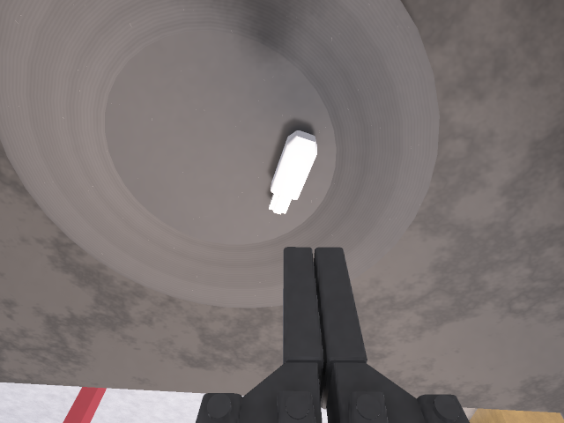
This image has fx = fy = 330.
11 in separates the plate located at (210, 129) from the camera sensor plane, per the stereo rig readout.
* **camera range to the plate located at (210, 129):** 11 in
